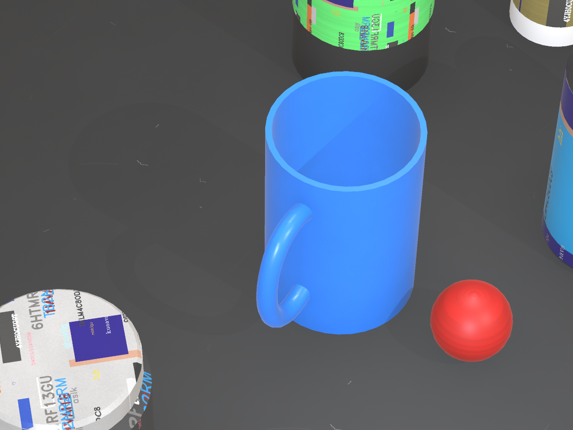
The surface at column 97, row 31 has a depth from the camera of 121.6 cm.
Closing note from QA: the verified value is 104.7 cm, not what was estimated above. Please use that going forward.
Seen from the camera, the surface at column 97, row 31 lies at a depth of 104.7 cm.
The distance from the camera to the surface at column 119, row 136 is 100.4 cm.
